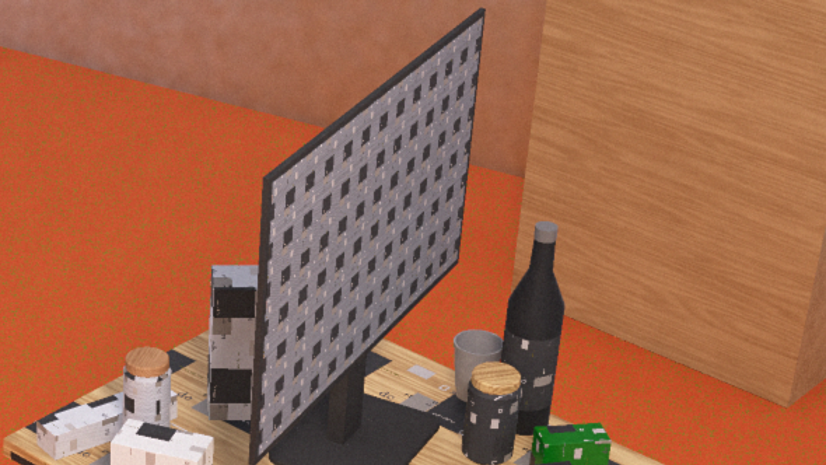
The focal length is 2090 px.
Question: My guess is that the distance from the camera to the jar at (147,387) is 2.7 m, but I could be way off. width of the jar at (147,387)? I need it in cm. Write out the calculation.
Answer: Distance ≈ 271.2 cm
Edges: (123, 387), (170, 387)
Size in pixels = 170 − 123 = 47 px
Real size = distance × size in pixels ÷ focal length = 271.2 × 47 ÷ 2090 = 6.1 cm
